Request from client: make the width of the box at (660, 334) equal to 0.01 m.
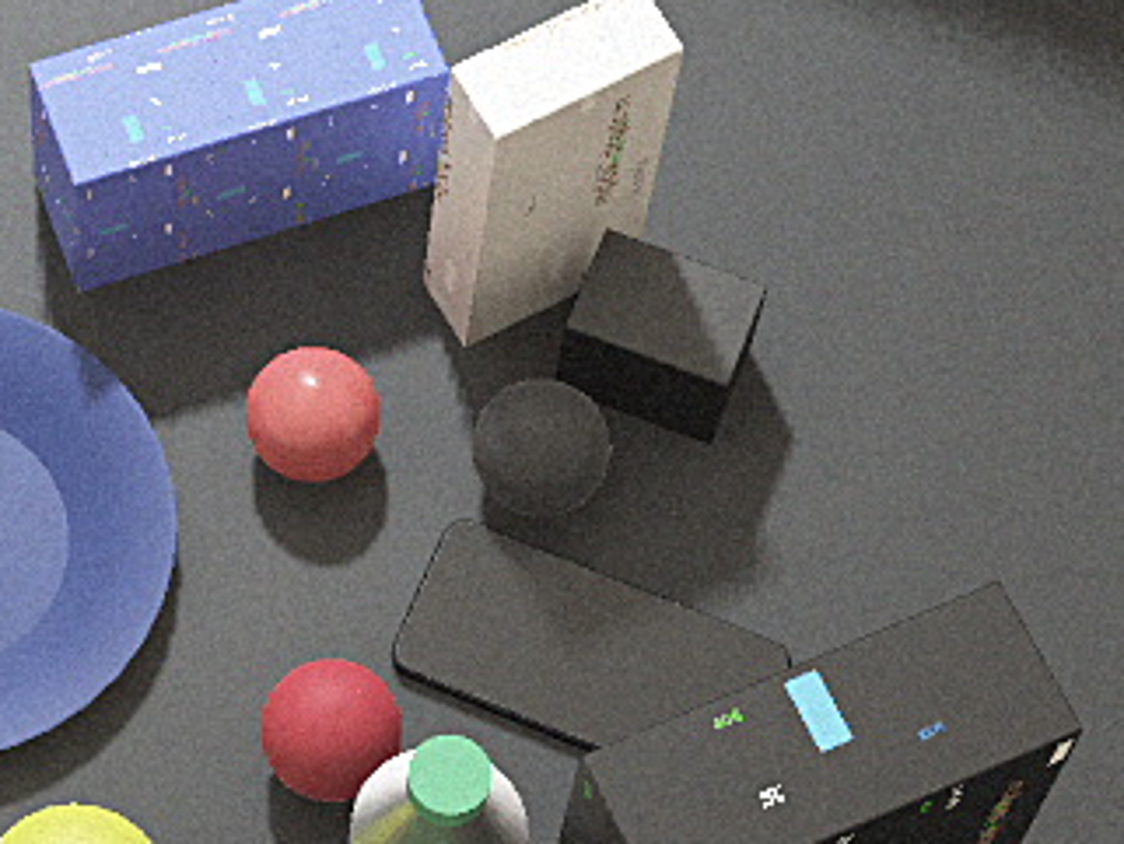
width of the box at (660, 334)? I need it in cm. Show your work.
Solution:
Depth ≈ 178.1 cm
Edge pixels: (577, 305), (740, 366)
Size in pixels = √((740 - 577)² + (366 - 305)²) = 174 px
Focal length ≈ 4350 px
Real size = depth · size in pixels / focal length = 178.1 · 174 / 4350 = 7.1 cm
